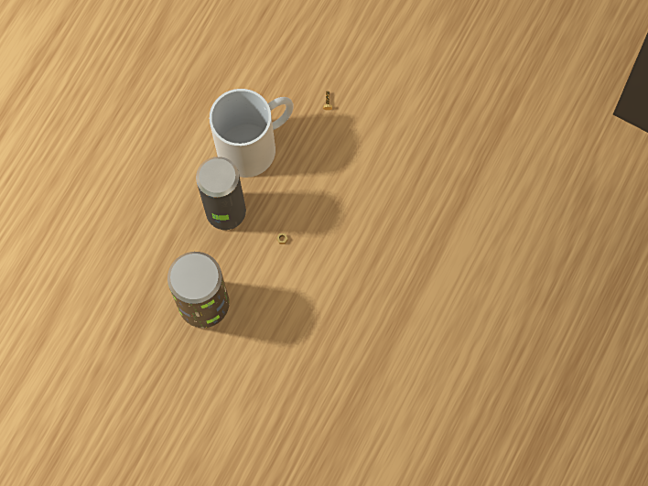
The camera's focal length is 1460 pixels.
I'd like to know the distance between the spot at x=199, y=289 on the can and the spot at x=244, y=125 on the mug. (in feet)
1
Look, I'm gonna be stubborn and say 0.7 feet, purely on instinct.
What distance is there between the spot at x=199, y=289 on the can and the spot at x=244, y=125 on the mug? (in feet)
1
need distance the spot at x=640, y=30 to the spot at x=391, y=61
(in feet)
1.1
